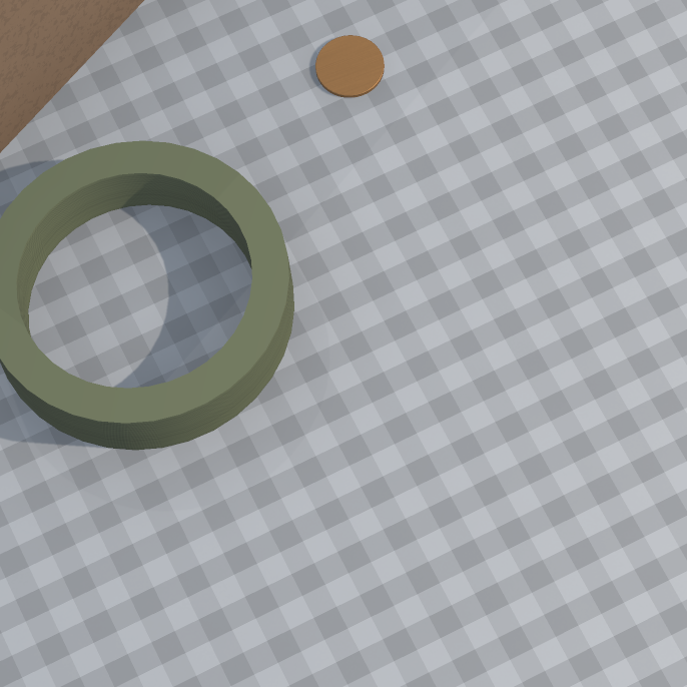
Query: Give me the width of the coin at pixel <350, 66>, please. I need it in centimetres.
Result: 2.3
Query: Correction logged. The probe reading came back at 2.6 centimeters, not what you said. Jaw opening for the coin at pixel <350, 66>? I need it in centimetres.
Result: 2.6
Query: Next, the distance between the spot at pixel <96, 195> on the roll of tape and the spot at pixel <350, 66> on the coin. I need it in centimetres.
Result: 11.1
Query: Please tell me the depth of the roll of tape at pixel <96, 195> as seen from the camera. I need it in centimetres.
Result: 98.8
